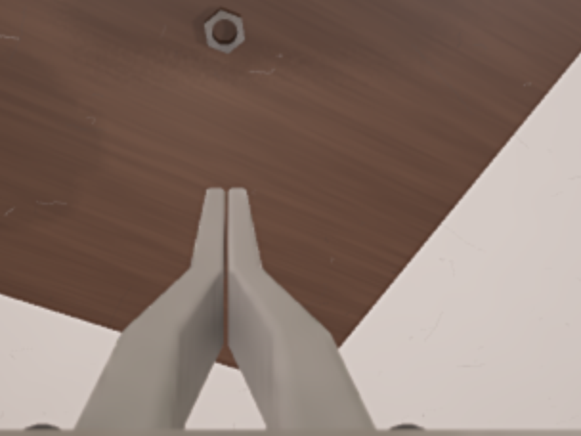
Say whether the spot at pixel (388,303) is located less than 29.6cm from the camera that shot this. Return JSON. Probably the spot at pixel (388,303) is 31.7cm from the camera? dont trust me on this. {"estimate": true}
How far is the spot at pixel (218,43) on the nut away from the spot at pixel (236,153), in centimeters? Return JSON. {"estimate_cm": 4.7}
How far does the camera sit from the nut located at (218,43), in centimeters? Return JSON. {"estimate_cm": 16.4}
